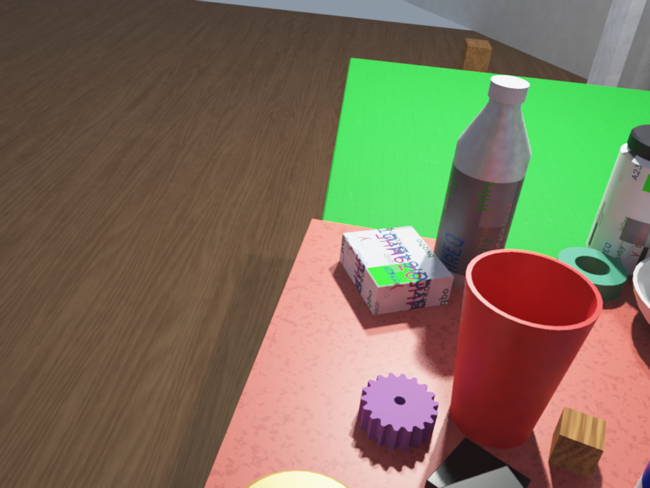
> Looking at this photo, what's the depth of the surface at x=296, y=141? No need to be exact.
Roughly 269 centimeters
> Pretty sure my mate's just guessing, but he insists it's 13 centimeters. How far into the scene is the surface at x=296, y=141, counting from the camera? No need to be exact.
Roughly 269 centimeters
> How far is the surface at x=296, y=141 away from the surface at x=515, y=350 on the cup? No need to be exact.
Roughly 239 centimeters
